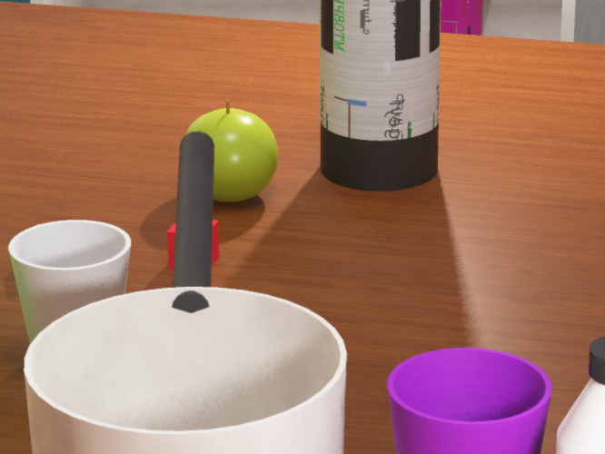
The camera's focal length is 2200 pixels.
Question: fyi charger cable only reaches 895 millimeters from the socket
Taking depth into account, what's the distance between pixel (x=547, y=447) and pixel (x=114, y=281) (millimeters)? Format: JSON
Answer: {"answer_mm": 276}

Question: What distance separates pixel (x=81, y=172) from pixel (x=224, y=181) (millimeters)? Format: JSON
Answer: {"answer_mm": 141}

